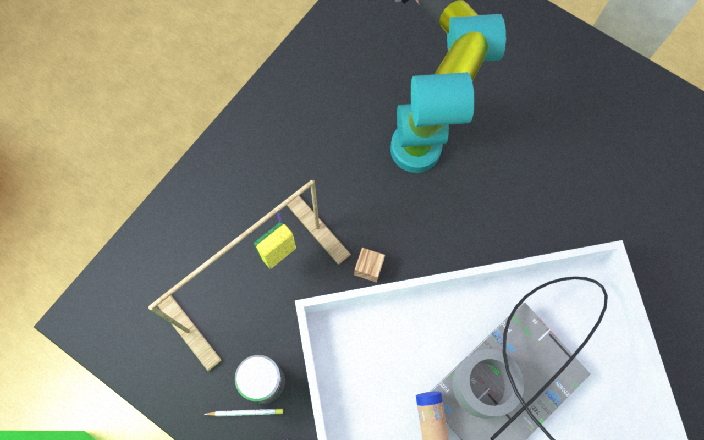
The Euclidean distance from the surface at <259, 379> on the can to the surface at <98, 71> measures 147 centimeters.
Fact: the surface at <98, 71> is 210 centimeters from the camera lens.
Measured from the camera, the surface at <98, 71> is 210 centimeters away.
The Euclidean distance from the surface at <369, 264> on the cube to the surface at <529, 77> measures 53 centimeters.
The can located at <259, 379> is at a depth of 104 centimeters.
